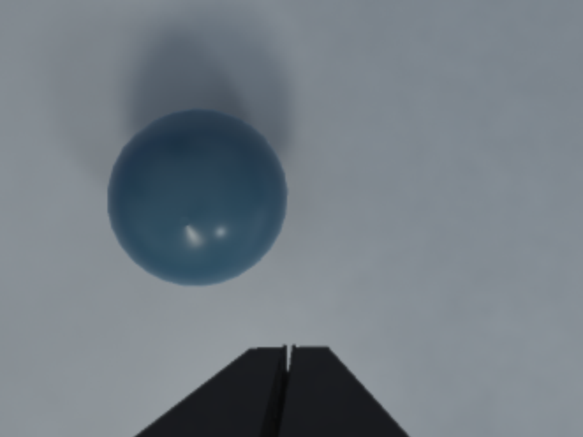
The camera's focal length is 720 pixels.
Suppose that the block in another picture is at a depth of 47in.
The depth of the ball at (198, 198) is 10in.
